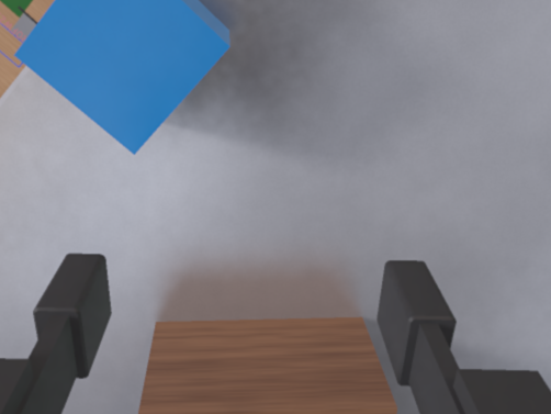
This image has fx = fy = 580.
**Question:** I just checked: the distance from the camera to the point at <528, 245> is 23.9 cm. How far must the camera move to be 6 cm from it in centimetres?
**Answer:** 17.9

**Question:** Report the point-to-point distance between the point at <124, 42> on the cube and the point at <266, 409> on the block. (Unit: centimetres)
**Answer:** 12.4

